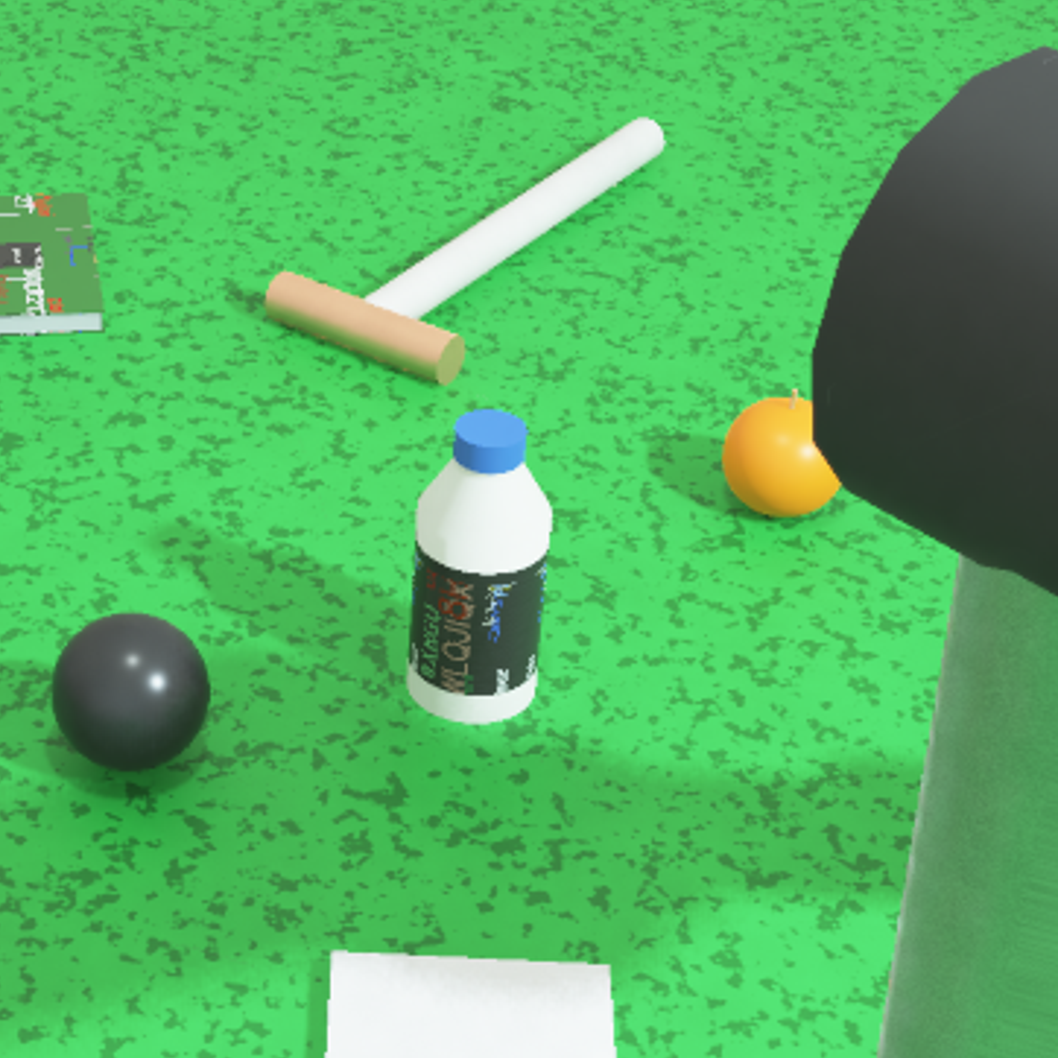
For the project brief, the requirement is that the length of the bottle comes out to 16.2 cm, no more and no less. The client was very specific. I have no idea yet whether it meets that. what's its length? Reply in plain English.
Along its longest axis, the bottle measures 13.8 cm.

